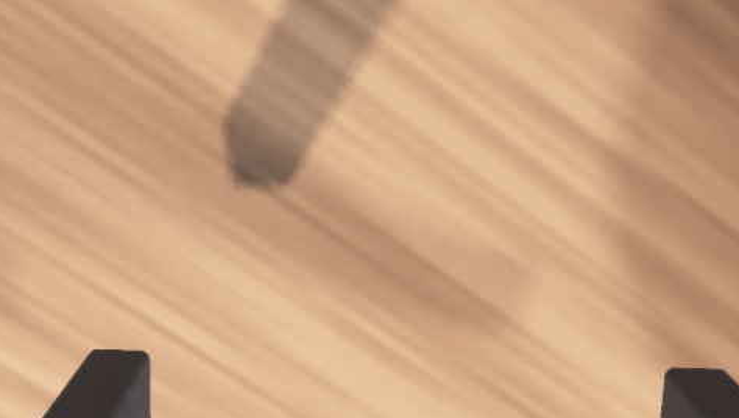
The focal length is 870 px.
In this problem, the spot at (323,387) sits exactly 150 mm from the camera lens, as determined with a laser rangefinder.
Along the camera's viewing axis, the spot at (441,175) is 134 mm out.
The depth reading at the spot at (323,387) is 150 mm.
